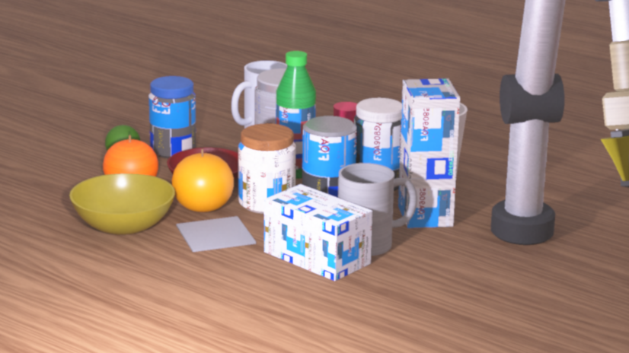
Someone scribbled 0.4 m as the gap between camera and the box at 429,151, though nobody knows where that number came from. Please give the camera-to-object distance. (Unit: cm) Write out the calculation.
Real size ≈ 19.9 cm
Opposite edges: (426, 227), (431, 79)
Size in the image = √((431 - 426)² + (227 - 79)²) = 148 px
Focal length ≈ 1540 px
Depth = focal length · real size / size in the image = 1540 · 19.9 / 148 = 207.1 cm
